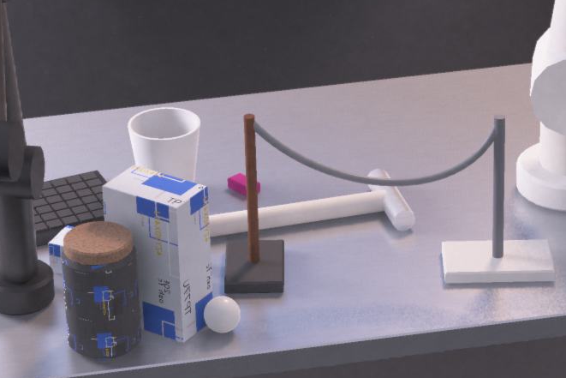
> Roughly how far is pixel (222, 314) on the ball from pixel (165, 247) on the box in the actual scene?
approx. 0.3 feet
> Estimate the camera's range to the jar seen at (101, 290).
approx. 8.6 feet
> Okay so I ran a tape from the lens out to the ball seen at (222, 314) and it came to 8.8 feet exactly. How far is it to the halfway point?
4.4 feet
